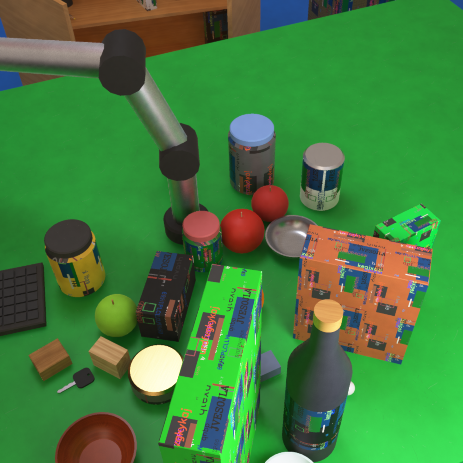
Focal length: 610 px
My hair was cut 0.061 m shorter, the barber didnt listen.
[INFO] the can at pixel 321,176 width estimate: 0.072 m.
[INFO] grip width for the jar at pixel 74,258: 0.077 m.
